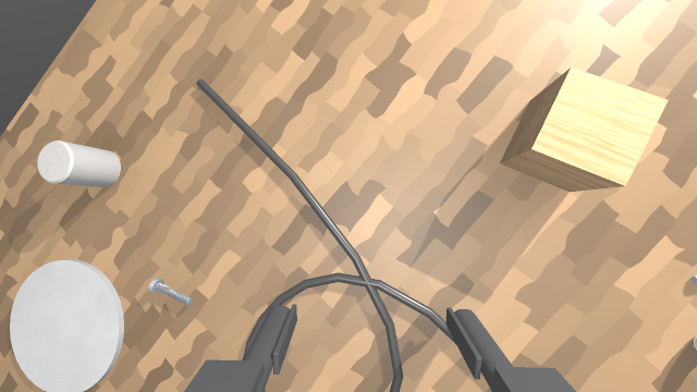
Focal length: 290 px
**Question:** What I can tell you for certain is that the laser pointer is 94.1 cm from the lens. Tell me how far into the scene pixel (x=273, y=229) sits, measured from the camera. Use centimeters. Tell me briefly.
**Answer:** Around 19.1 cm.

